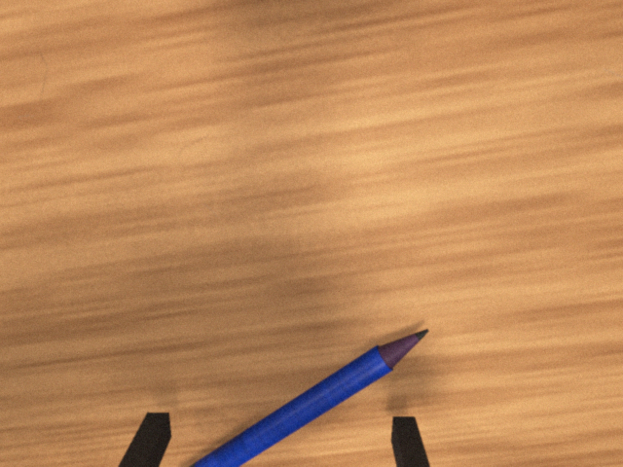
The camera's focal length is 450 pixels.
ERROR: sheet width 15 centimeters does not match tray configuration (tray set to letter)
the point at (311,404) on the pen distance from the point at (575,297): 9.5 centimeters.
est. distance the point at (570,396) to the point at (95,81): 18.8 centimeters.
